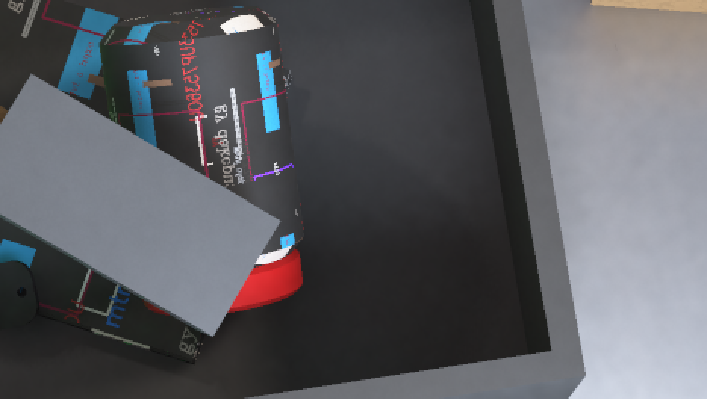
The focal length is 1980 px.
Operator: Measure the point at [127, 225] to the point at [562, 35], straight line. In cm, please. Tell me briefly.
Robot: Straight line: 23.6 cm.
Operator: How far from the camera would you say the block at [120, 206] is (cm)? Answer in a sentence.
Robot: The depth is 66.6 cm.
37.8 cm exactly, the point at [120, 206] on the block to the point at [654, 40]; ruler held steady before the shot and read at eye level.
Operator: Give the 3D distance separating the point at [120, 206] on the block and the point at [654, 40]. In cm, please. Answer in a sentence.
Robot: The answer is 37.8 cm.
